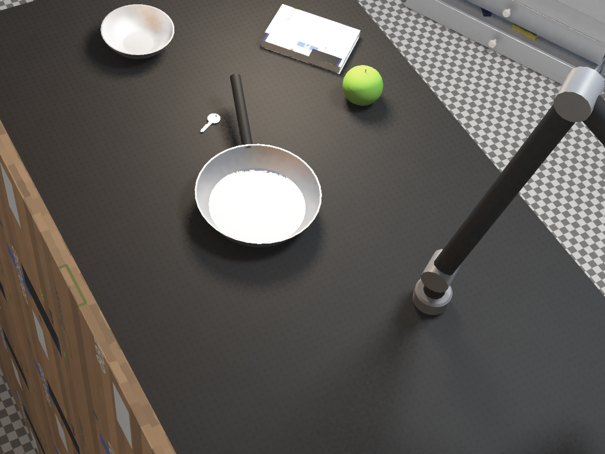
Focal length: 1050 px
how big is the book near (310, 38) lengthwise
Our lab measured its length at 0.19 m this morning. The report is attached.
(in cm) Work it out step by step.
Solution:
True span ~ 19.0 cm (from the question)
So the length is 19.0 cm.
